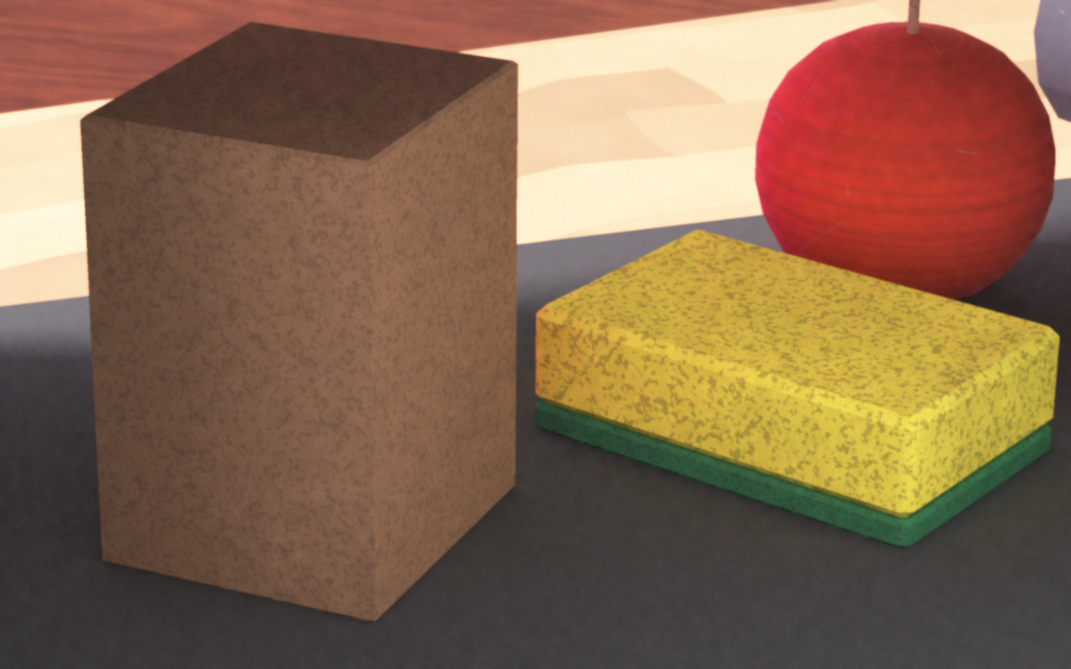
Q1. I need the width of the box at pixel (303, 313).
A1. 8 cm.

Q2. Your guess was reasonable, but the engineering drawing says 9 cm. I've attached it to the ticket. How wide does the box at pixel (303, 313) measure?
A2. 9 cm.

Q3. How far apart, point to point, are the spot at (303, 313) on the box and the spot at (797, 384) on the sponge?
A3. 11 cm.

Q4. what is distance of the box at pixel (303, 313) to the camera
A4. 58 cm.

